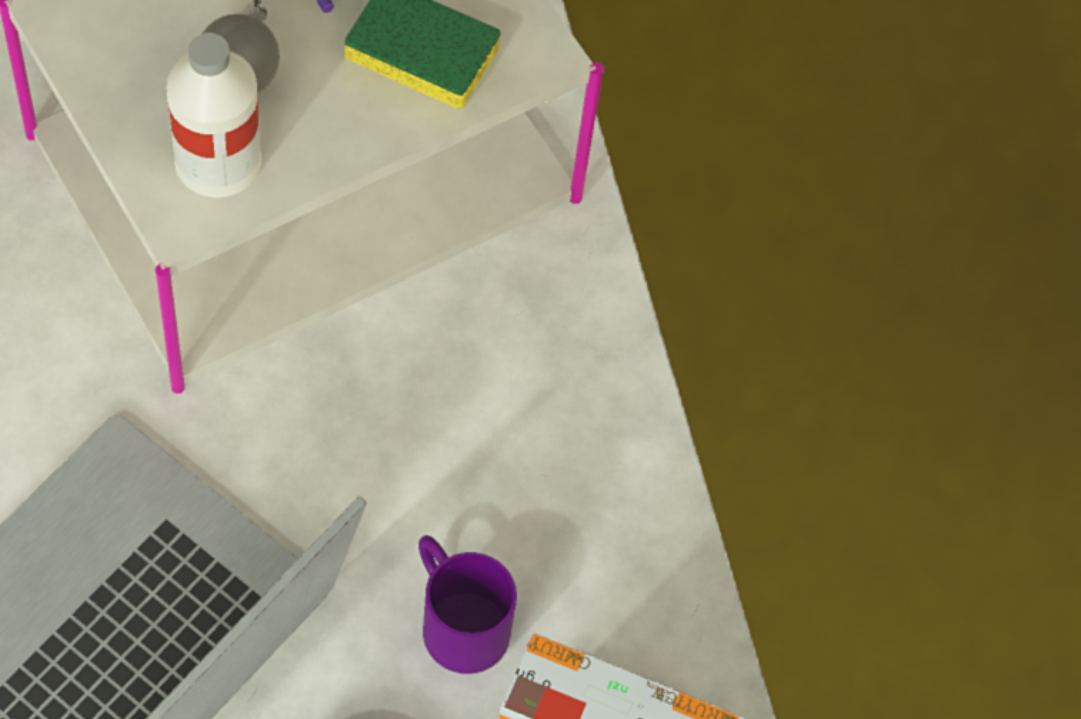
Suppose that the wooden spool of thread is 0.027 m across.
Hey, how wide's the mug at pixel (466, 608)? I'd say 0.08 m.
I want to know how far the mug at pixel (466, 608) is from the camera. Estimated at 2.02 m.
